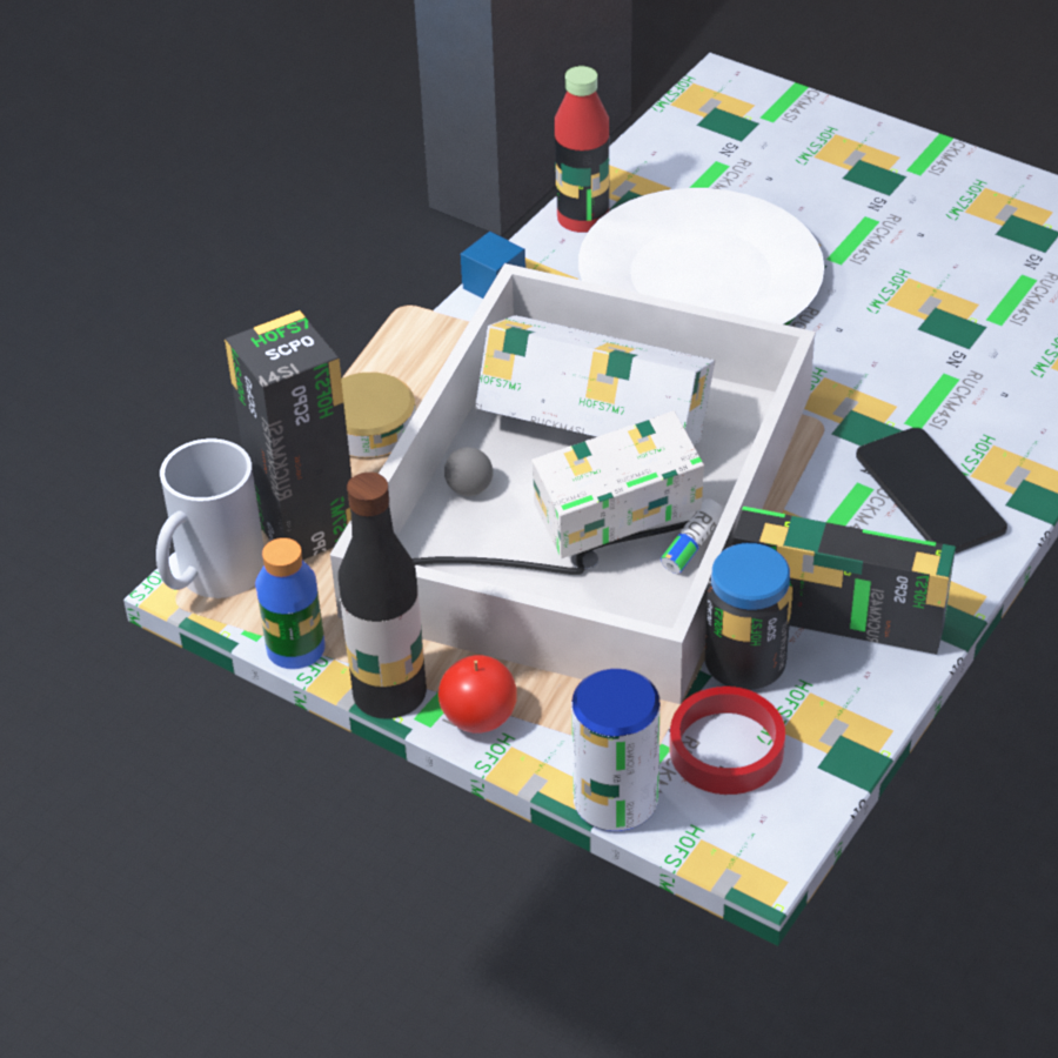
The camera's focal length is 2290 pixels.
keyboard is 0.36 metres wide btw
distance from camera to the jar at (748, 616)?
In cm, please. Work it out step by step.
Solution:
Actual size ≈ 6.5 cm
Edges: (707, 613), (789, 619)
Size in pixels = √((789 − 707)² + (619 − 613)²) = 82 px
Distance = focal length × actual size ÷ size in pixels = 2290 × 6.5 ÷ 82 = 181.5 cm
